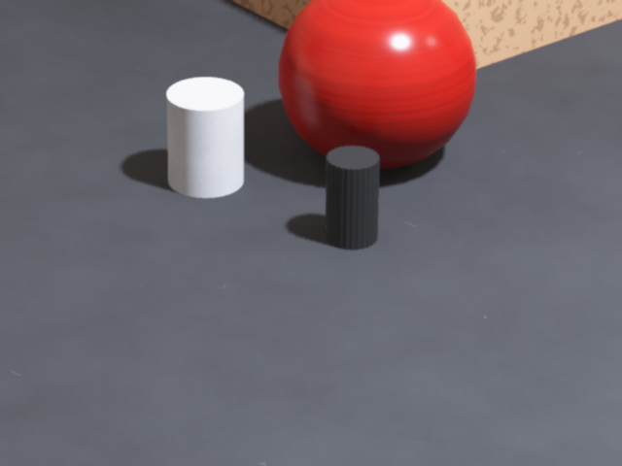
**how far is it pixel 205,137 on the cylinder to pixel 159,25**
Around 15.1cm.

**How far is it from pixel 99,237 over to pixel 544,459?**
About 19.3cm, straight-line.

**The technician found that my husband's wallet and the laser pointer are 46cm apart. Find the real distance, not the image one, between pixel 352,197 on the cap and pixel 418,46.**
Close to 6.2cm.

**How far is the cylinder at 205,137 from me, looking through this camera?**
It's roughly 89.7cm from the lens.

